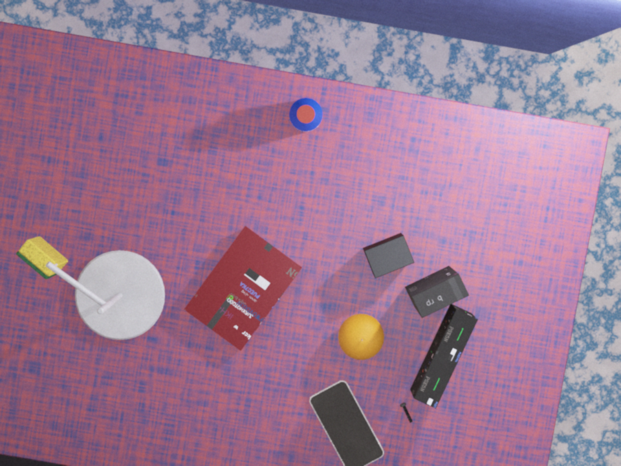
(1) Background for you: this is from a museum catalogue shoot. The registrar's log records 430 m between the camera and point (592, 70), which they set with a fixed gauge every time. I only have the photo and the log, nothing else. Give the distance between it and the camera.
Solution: I think there's been a mix-up: it looks like 3.49 m, not 430 m.
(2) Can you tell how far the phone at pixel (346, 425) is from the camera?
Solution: Close to 2.6 m.
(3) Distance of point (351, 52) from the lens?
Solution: 3.49 m.
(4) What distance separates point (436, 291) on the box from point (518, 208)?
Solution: ~0.27 m
